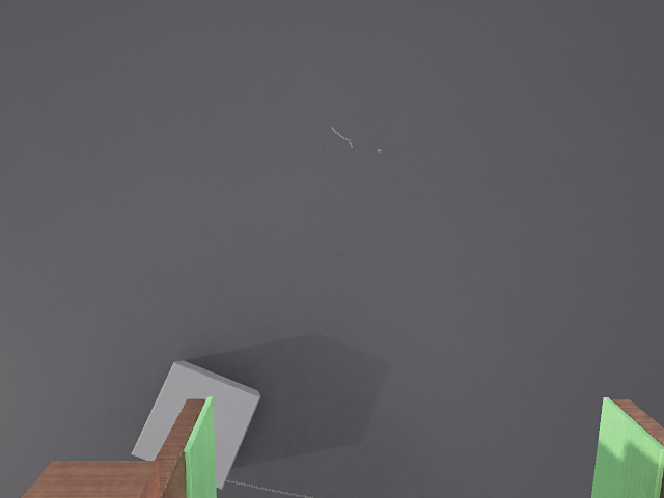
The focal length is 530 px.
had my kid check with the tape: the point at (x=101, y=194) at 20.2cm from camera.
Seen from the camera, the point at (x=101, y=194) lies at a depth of 20.2cm.
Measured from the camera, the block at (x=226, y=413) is 16.6cm away.
